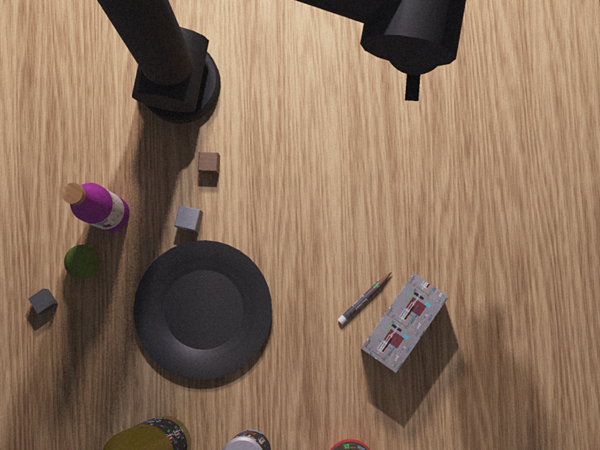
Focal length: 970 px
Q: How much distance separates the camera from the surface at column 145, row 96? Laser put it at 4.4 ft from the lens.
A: 4.4 ft
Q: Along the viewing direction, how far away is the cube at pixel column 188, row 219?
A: ~4.6 ft
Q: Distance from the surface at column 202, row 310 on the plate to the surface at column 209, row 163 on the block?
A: ~0.7 ft
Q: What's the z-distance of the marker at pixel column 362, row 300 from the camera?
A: ~4.6 ft
